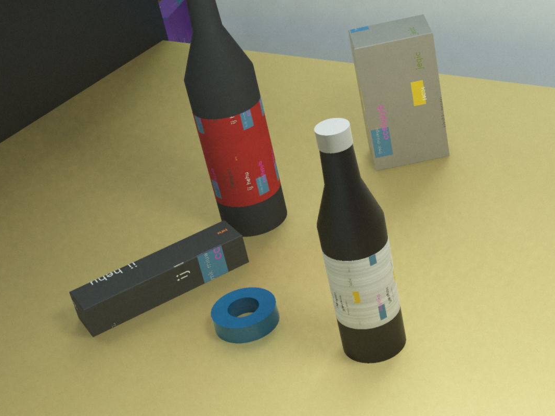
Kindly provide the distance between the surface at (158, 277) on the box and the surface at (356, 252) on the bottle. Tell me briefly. Around 10.9 inches.
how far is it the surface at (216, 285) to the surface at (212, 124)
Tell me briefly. The distance is about 6.7 inches.
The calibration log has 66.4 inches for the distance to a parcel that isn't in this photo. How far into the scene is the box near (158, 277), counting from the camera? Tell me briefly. I'd estimate 44.8 inches.
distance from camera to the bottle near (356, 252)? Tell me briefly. About 37 inches.
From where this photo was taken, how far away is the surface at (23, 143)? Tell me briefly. Roughly 61.7 inches from the viewpoint.
